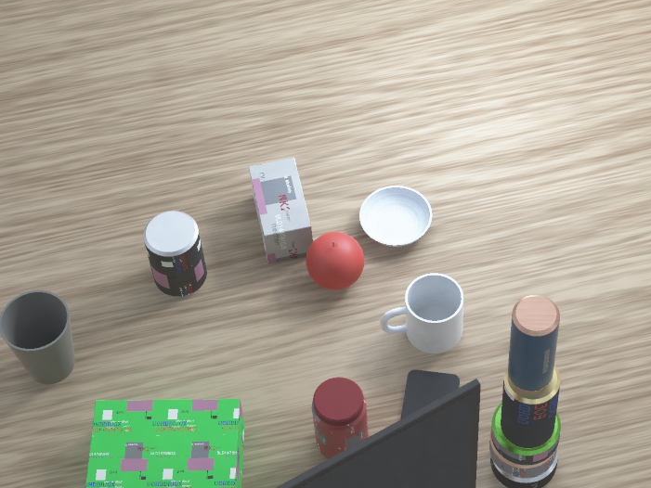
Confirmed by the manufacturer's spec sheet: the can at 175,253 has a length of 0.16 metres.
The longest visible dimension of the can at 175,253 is 0.16 metres.
